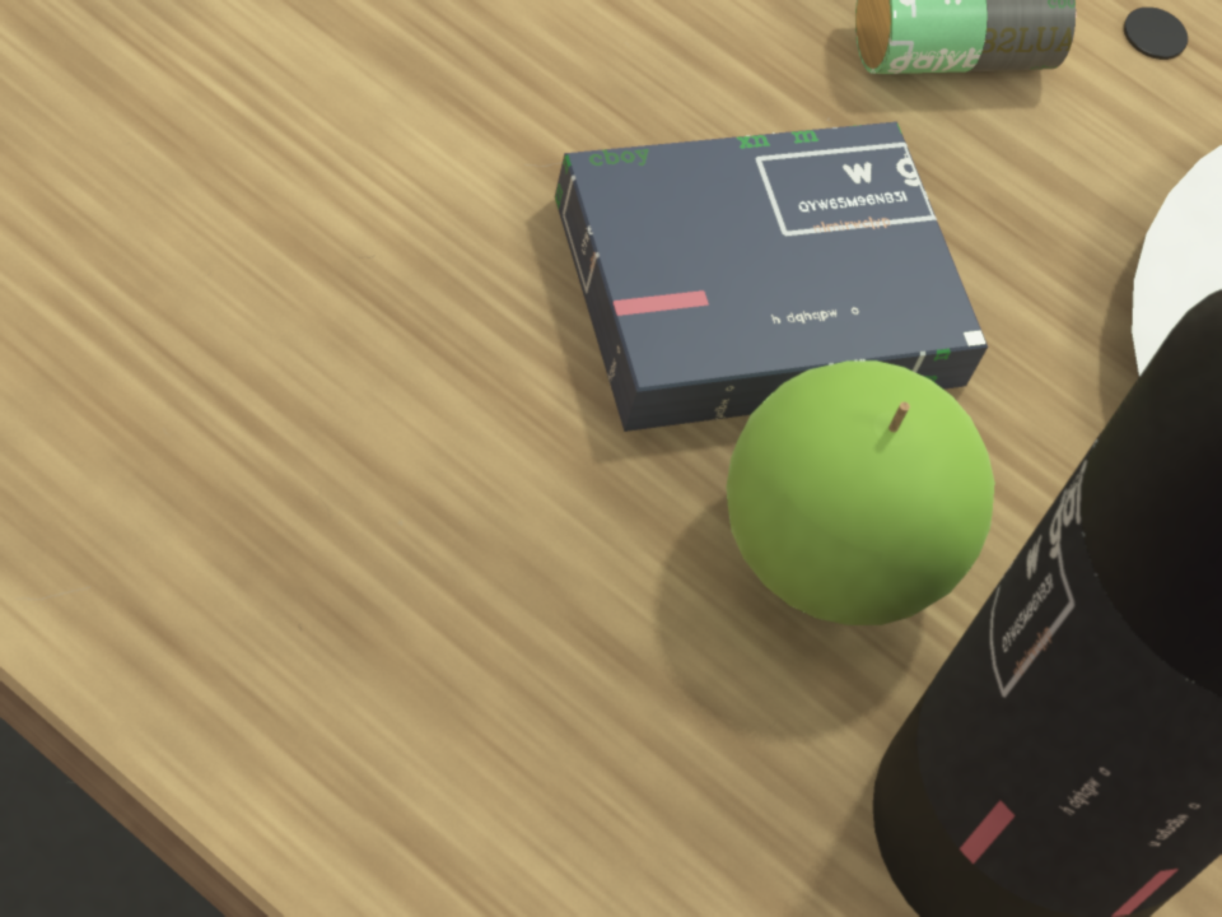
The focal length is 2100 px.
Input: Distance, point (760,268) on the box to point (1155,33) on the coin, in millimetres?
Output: Roughly 193 mm.
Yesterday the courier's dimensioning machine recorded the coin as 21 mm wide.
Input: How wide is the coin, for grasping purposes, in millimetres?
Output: It's 21 mm, as stated.
